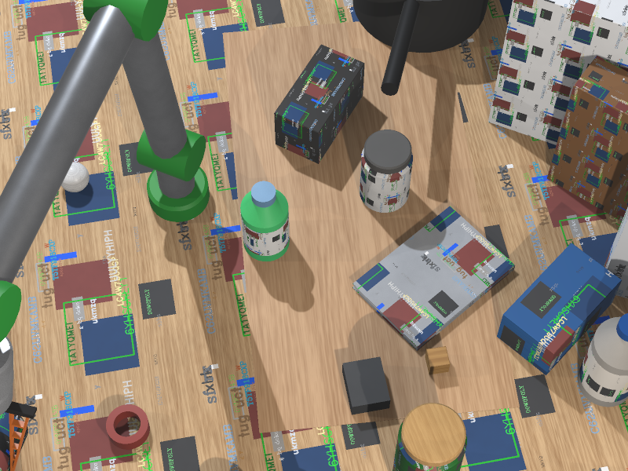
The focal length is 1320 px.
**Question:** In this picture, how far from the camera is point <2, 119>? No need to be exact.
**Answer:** about 1.8 m

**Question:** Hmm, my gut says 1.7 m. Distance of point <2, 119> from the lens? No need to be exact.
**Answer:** about 1.8 m

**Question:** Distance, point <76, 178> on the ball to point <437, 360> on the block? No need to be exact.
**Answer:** about 0.5 m

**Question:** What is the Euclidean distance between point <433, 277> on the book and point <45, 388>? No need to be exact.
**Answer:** about 0.5 m

